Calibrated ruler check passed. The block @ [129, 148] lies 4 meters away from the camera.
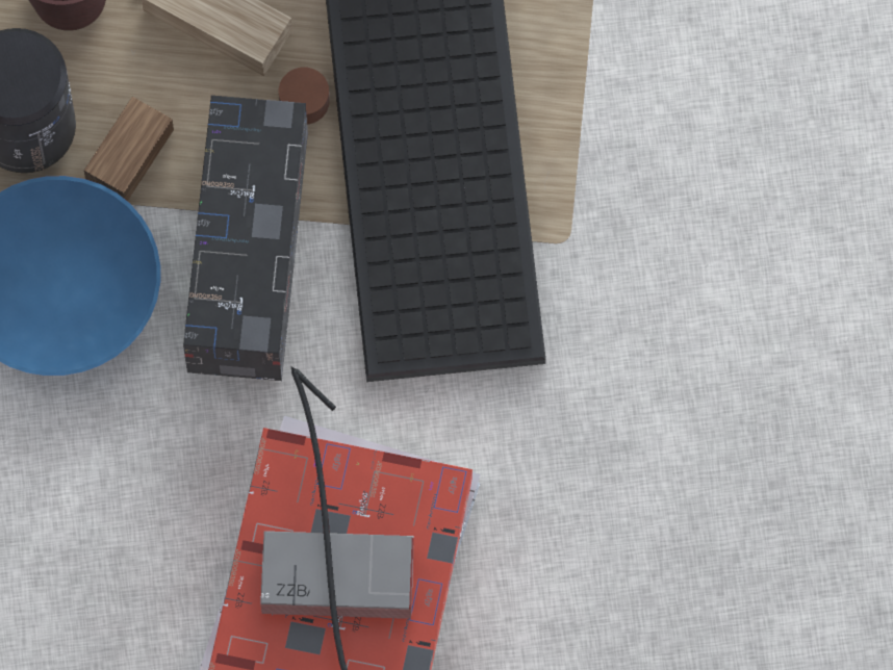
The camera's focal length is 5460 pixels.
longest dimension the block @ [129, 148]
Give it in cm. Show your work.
Distance from the camera = 400.0 cm, as given
Endpoints: (105, 186), (155, 109)
Span in the image = sqrt((155 - 105)**2 + (186 - 109)**2) = 92 px
Real span = distance from the camera * span in the image / focal length = 400.0 * 92 / 5460 = 6.7 cm
